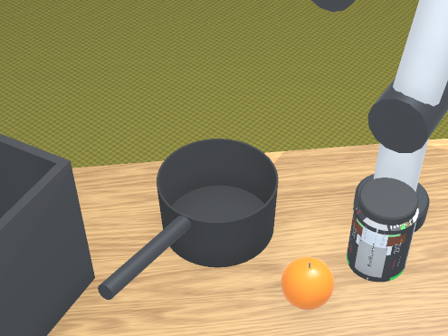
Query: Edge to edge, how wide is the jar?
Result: 0.081m
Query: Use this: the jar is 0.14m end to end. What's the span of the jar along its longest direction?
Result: 0.14m
